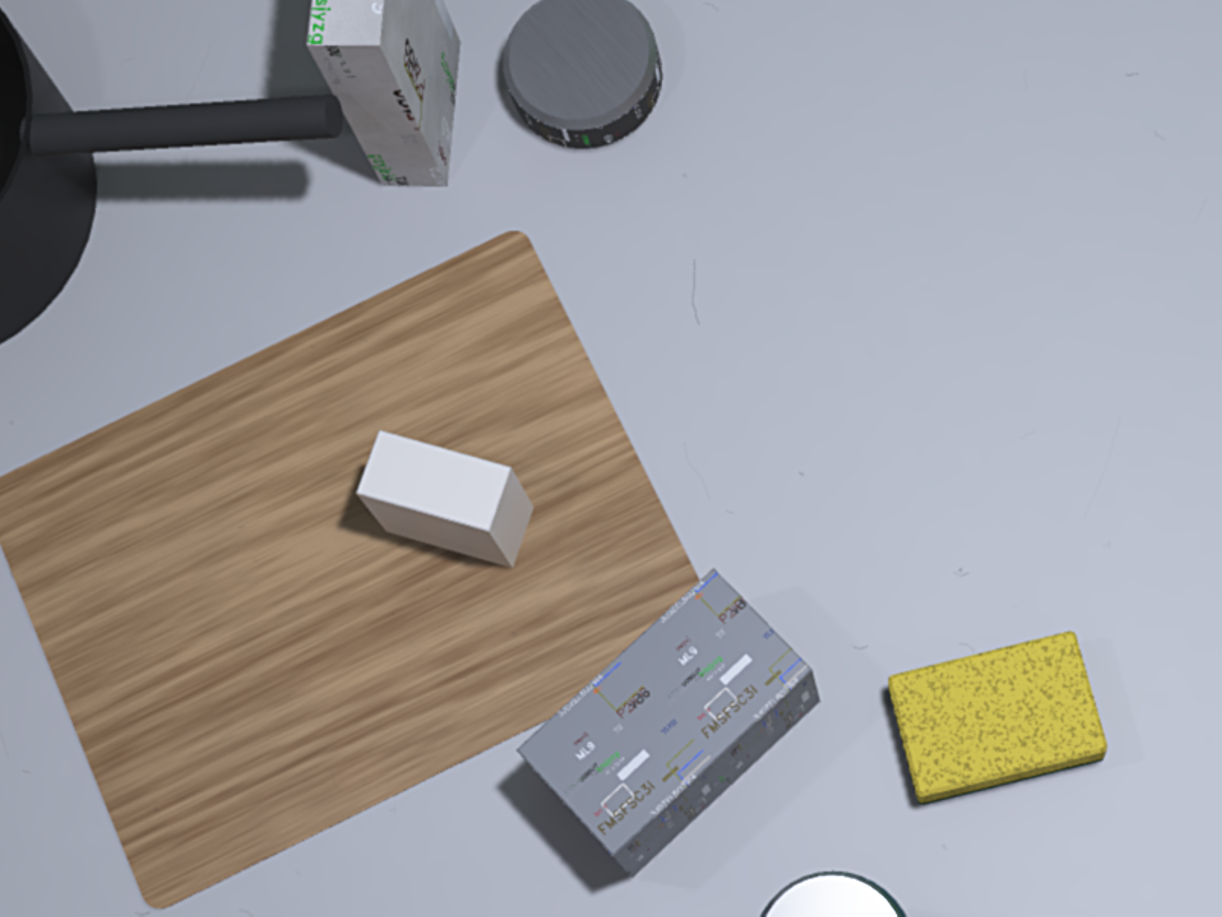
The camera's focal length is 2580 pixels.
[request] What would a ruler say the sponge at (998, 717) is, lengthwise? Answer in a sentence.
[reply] The true length of the sponge at (998, 717), not its pixel size, is 0.1 meters.
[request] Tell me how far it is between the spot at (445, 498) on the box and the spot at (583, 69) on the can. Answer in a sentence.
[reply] Going straight from the spot at (445, 498) on the box to the spot at (583, 69) on the can covers 0.26 meters.
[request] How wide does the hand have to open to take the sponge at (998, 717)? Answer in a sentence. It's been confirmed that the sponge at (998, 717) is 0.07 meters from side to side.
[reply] The physical width of the sponge at (998, 717) comes out to 0.07 meters.
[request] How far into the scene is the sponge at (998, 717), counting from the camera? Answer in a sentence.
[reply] Along the camera's viewing axis, the sponge at (998, 717) is 1.37 meters out.
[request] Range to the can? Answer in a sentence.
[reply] Measured from the camera, the can is 1.5 meters away.
